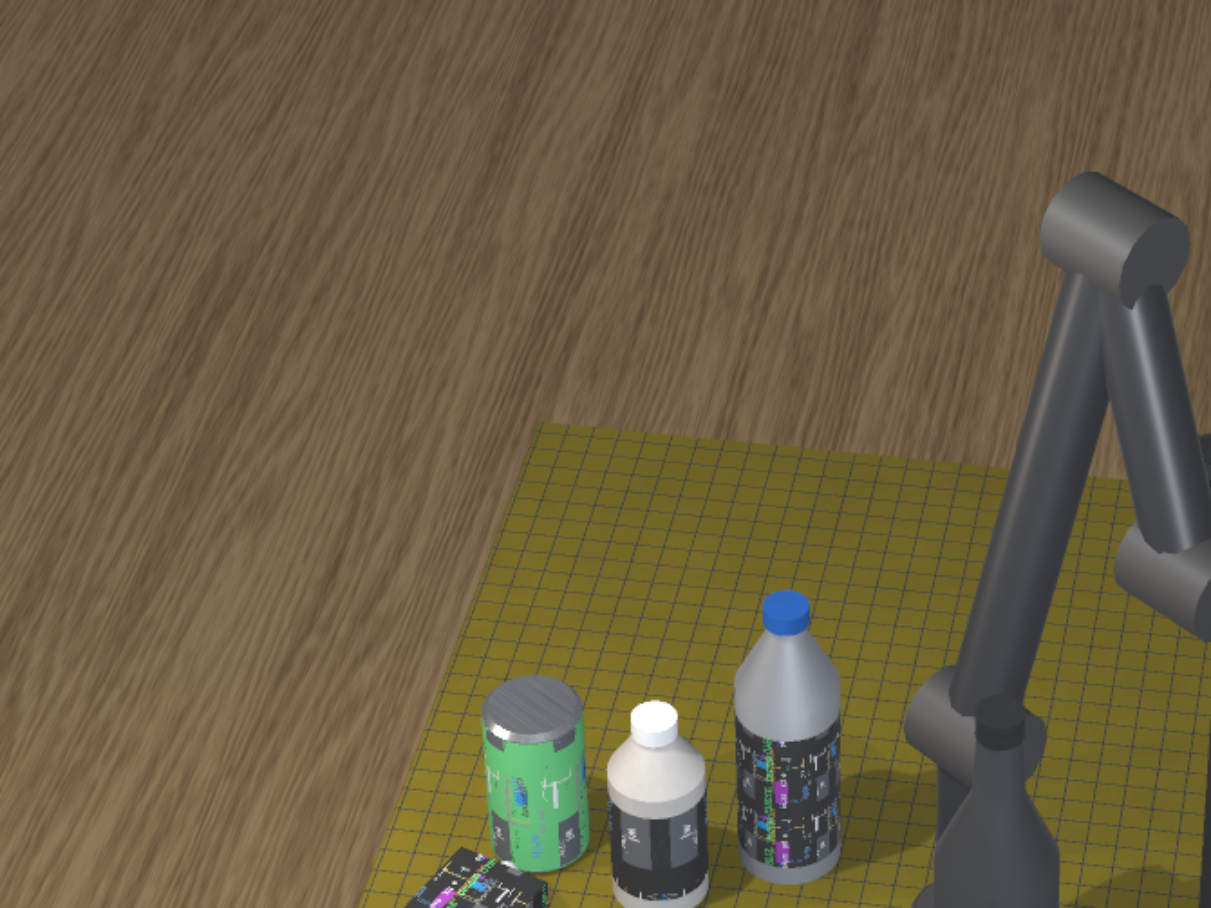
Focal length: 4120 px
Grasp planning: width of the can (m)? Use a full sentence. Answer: The can has a width of 0.06 m.
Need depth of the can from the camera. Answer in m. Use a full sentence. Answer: Relative to the camera, the can sits at a depth of 2.67 m.
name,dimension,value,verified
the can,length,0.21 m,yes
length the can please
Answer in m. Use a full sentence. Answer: The span of the can along its longest direction is 0.21 m.
